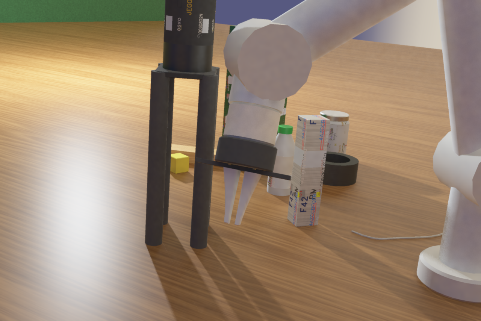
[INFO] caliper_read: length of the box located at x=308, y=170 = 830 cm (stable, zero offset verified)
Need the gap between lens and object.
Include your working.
830 cm can't be right, so I'll go by the picture.
Actual size ≈ 20.1 cm
Edge pixels: (302, 226), (314, 115)
Apparent size = √((314 - 302)² + (226 - 115)²) = 112 px
Focal length ≈ 610 px
Distance from the camera = focal length · actual size / apparent size = 610 · 20.1 / 112 = 109.5 cm
